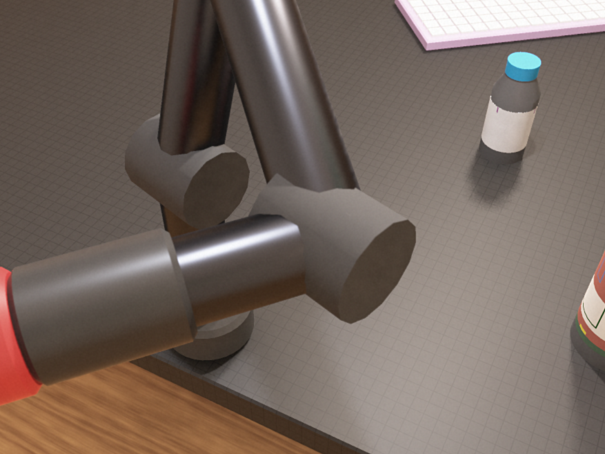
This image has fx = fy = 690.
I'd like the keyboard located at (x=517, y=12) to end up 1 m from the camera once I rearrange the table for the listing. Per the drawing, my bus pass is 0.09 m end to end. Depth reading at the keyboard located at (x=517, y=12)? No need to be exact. Approx. 0.9 m
